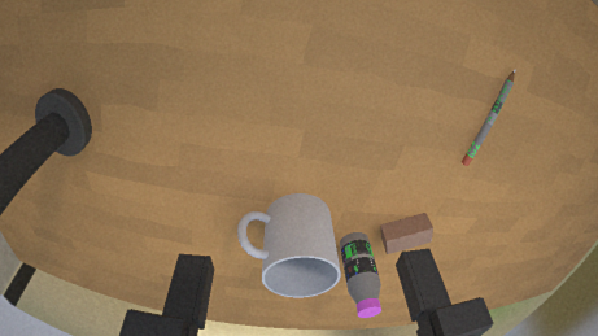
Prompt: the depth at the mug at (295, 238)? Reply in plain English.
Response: About 29.7 centimeters.

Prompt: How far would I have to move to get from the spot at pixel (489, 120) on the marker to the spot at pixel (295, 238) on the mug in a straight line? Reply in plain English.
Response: Around 27.4 centimeters, point to point.

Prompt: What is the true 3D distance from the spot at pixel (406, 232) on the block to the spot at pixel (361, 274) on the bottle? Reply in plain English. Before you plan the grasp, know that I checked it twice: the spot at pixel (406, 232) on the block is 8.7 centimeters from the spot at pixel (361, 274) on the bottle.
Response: I get 8.7 centimeters.

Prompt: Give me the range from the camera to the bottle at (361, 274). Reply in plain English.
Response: The camera is 34.6 centimeters from the bottle at (361, 274).

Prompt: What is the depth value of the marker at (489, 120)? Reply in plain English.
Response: The depth is 29.9 centimeters.

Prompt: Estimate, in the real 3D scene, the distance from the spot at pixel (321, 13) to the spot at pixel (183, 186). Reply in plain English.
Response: Straight line: 26 centimeters.

